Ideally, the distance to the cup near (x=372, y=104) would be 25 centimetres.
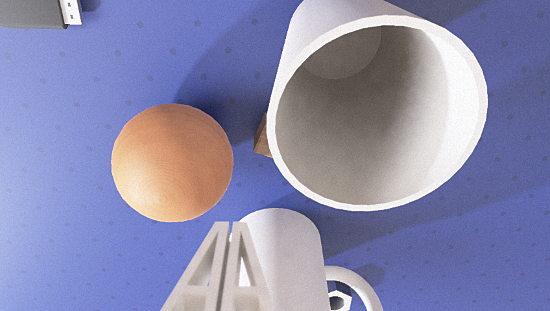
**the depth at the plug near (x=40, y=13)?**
I'd estimate 22.8 centimetres.

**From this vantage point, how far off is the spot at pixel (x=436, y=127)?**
It's 18 centimetres away.

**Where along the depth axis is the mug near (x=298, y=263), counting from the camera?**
Somewhere near 26.9 centimetres.

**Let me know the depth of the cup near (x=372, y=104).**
Looks like 22.5 centimetres.

